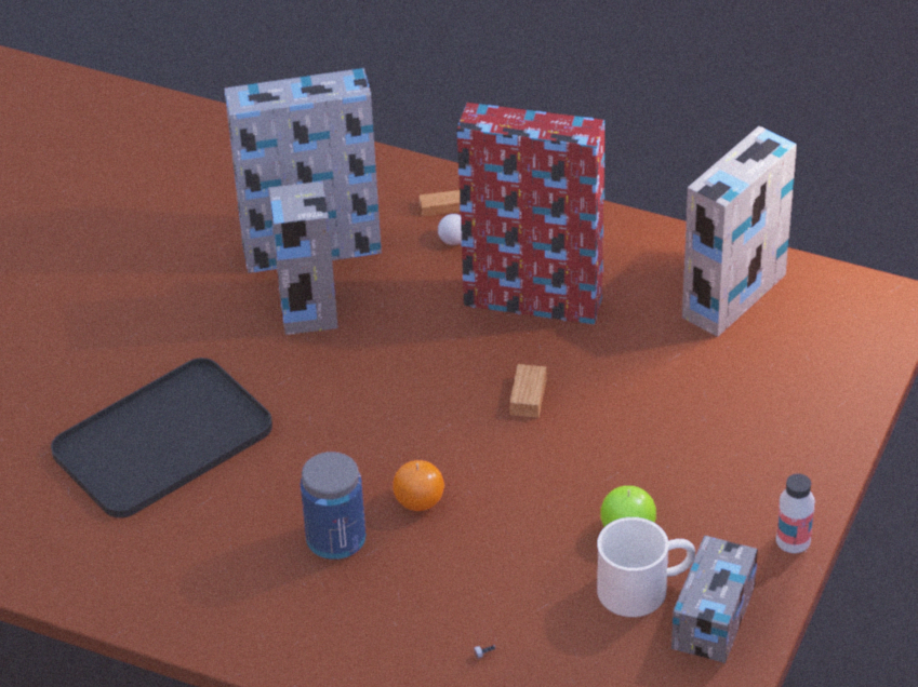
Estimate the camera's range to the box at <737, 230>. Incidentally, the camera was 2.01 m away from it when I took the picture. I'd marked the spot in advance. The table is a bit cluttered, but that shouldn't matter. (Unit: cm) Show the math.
Distance from the camera: about 201.0 cm, as given
Answer: 201.0 cm
